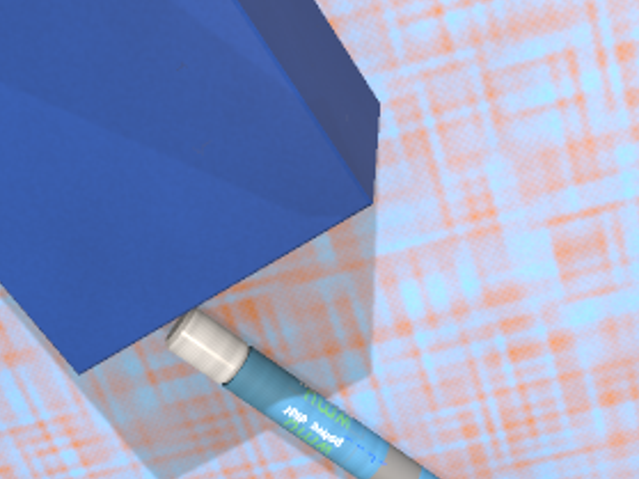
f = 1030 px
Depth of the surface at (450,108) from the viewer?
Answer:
about 187 mm
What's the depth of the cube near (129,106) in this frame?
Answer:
about 138 mm
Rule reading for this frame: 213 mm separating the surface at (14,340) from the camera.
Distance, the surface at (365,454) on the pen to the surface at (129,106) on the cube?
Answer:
about 98 mm
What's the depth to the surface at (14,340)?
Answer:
213 mm
